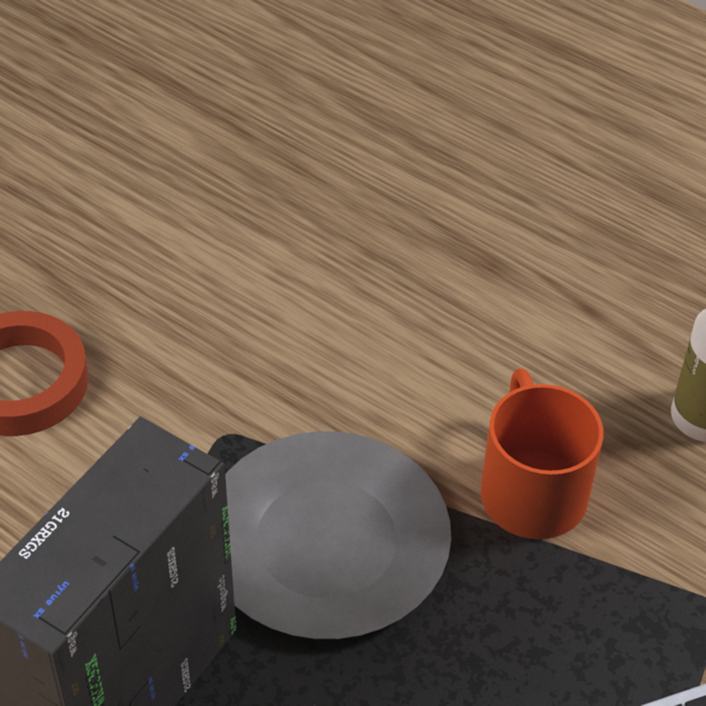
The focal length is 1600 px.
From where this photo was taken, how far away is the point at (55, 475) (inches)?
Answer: 46.9
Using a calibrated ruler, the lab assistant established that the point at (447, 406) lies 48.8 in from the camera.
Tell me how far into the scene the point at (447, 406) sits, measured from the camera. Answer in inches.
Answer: 48.8
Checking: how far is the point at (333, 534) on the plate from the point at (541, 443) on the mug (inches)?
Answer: 6.9
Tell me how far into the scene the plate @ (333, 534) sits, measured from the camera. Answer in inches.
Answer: 45.4
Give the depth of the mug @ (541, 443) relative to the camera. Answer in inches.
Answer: 47.2
